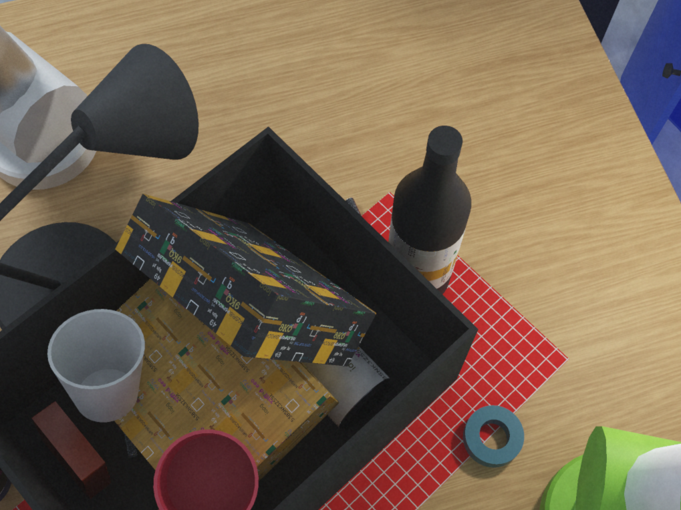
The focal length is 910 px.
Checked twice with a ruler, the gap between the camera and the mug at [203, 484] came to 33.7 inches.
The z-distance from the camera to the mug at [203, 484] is 33.7 inches.
